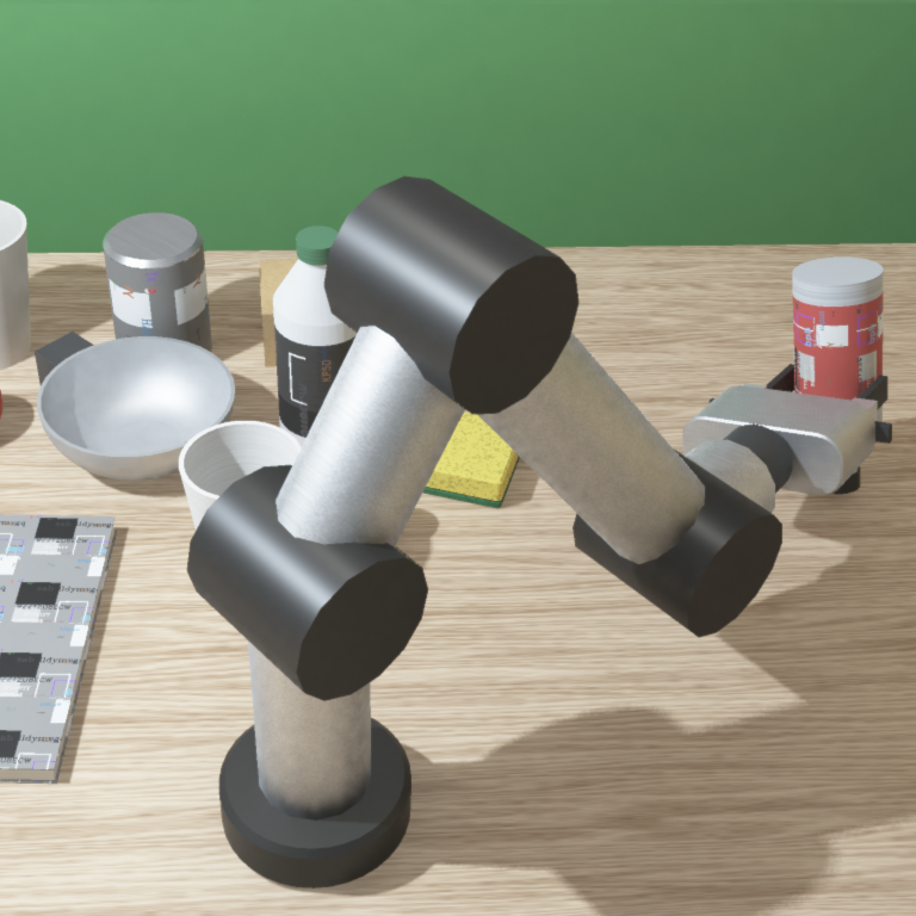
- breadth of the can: 71 mm
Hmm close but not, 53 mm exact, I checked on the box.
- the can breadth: 53 mm
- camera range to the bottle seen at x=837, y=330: 781 mm
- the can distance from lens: 853 mm
